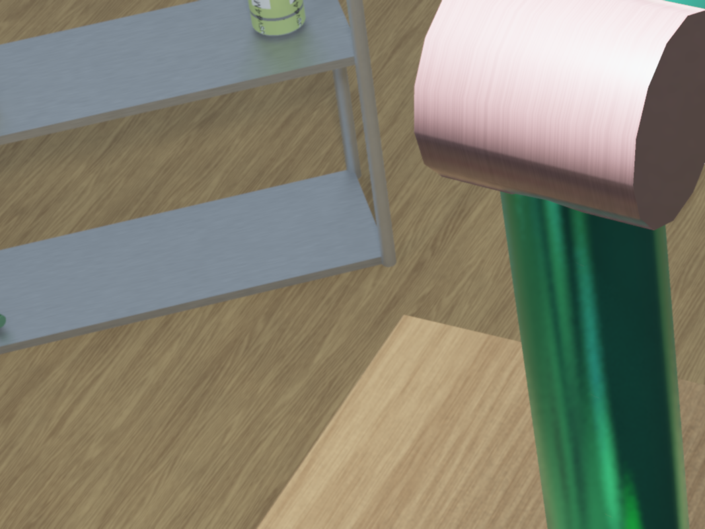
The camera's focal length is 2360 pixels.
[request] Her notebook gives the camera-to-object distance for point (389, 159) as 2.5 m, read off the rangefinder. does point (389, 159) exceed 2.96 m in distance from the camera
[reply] No.
